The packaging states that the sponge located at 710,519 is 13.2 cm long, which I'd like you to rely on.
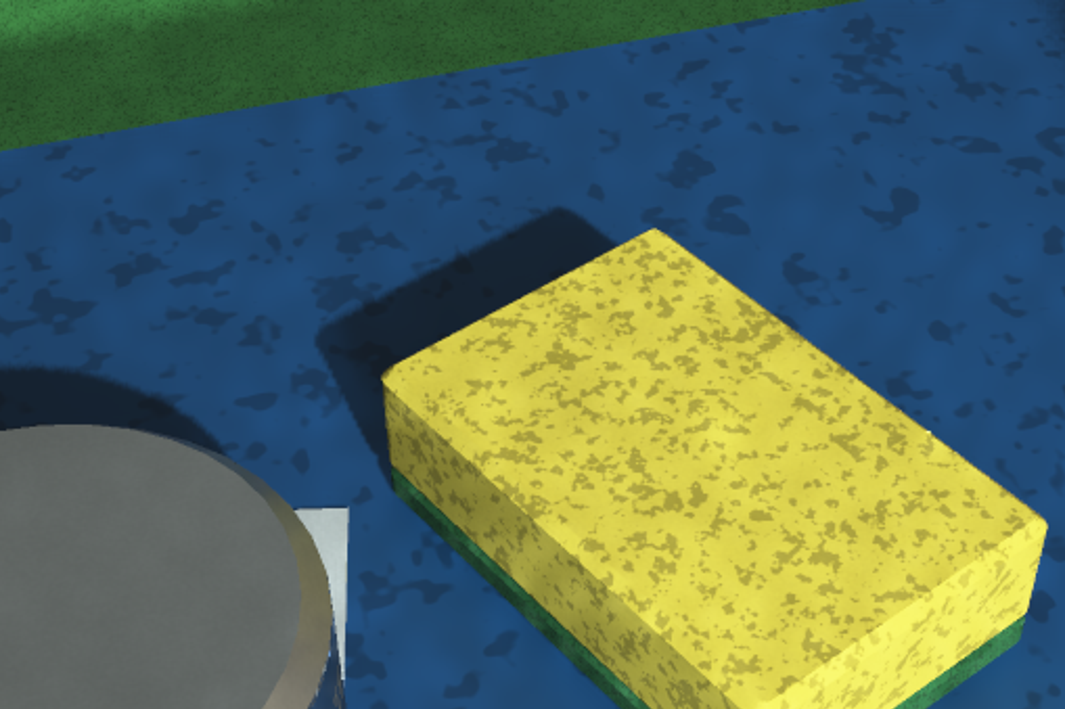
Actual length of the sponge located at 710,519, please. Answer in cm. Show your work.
Actual size = 13.2 cm (from the question)
There's nothing to calculate: the length is 13.2 cm.
